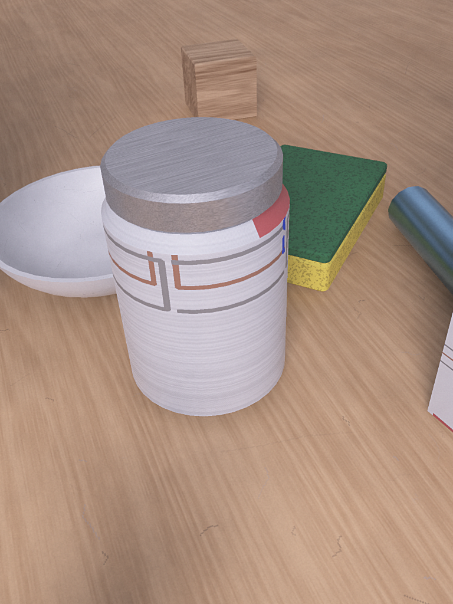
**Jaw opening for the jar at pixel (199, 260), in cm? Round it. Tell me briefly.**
The width across the jar at pixel (199, 260) works out to 7 cm.

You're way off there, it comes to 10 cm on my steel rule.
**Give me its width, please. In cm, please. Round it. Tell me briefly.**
The width across the jar at pixel (199, 260) works out to 10 cm.

